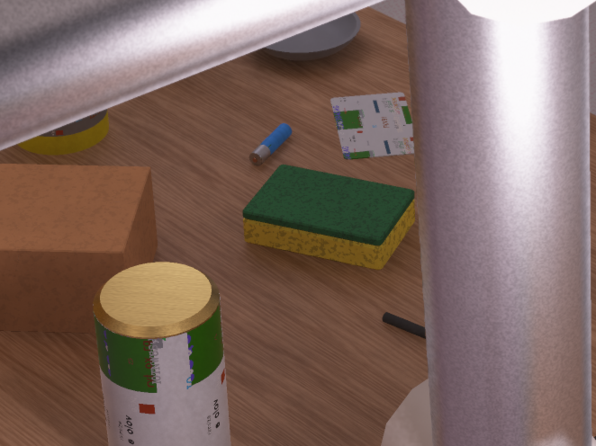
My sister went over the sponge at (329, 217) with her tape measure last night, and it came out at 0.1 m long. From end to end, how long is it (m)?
0.1 m
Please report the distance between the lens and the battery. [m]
1.36 m
